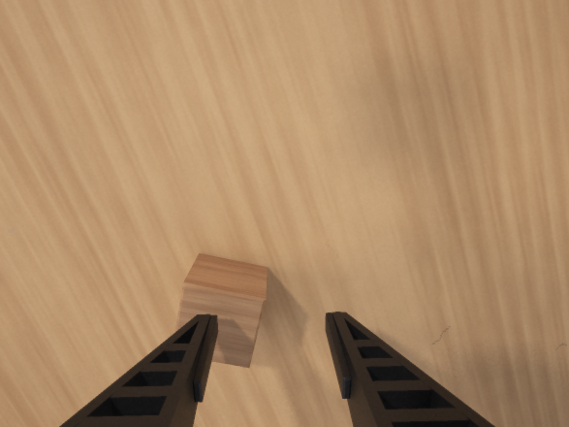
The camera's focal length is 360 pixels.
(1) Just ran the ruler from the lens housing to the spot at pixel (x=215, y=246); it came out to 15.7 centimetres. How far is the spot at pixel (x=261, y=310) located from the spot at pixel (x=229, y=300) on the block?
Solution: 1.2 centimetres
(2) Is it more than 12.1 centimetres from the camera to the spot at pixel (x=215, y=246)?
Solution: yes
